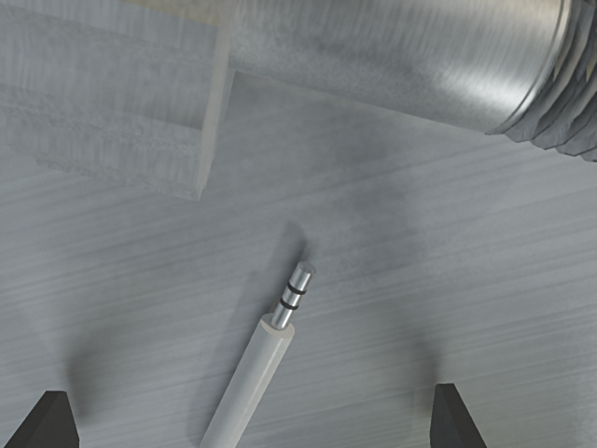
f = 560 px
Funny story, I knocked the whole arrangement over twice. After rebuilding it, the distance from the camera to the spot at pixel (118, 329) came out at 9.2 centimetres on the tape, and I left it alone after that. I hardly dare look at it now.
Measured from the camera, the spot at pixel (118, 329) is 9.2 centimetres away.
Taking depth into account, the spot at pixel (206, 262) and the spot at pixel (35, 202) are 2.6 centimetres apart.
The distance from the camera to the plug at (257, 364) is 8.8 centimetres.
